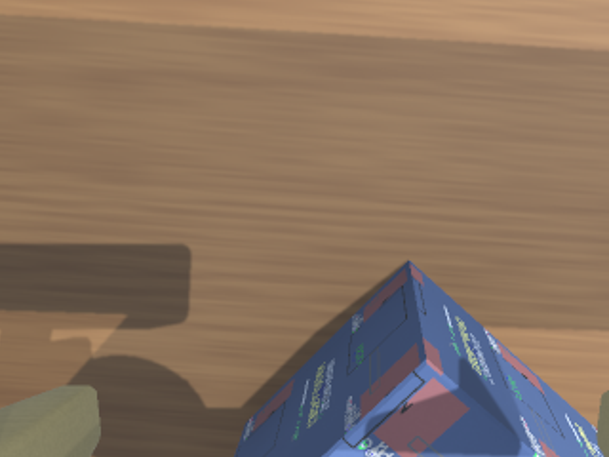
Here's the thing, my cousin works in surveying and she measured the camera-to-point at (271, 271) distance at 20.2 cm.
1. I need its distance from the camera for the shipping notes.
20.2 cm
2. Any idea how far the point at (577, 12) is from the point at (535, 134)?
about 3.6 cm
